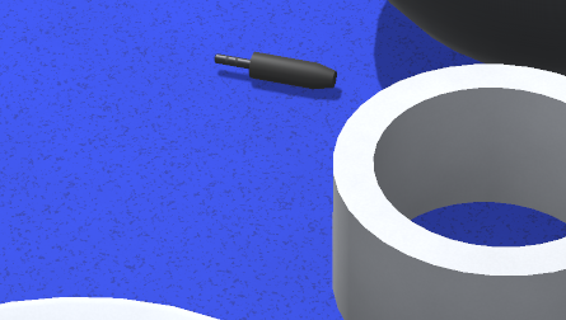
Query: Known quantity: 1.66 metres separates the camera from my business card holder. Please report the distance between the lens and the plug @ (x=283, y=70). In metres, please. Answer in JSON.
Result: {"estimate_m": 0.771}
